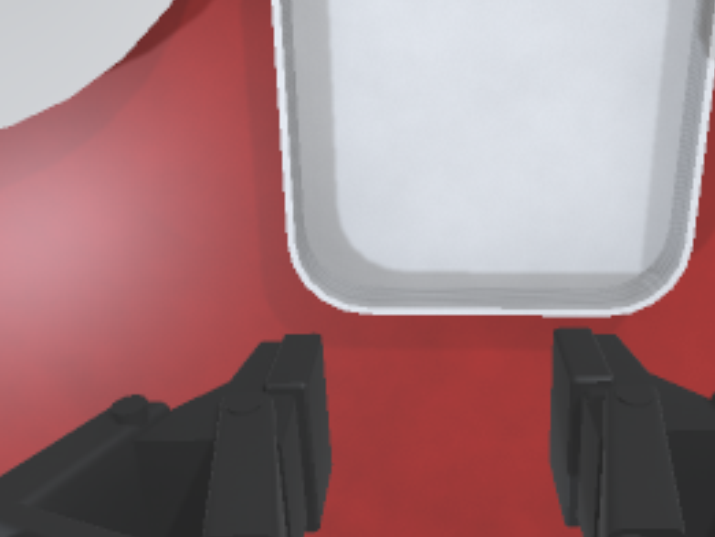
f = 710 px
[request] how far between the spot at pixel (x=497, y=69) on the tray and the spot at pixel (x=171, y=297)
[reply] Roughly 14.6 centimetres in a straight line.
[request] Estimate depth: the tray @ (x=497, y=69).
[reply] Roughly 22.6 centimetres from the viewpoint.
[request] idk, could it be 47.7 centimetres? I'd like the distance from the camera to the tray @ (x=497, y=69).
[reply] 22.6 centimetres, roughly.
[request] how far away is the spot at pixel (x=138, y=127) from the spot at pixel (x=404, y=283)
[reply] About 10.8 centimetres.
